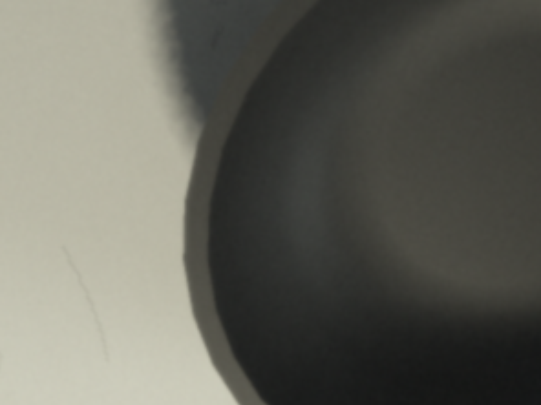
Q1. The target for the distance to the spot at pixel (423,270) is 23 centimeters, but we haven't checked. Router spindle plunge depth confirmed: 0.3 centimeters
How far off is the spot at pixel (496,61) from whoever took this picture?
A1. approximately 15.5 centimeters

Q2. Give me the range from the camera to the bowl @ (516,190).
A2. approximately 16.3 centimeters

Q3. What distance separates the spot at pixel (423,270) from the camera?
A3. approximately 16.8 centimeters

